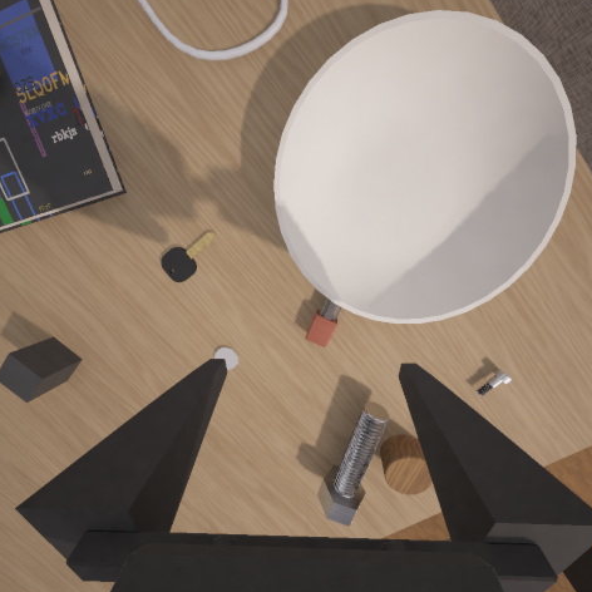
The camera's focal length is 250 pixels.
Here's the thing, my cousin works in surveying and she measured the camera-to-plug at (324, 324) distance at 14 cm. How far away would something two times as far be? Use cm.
28
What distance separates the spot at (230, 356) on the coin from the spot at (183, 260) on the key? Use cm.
6.7
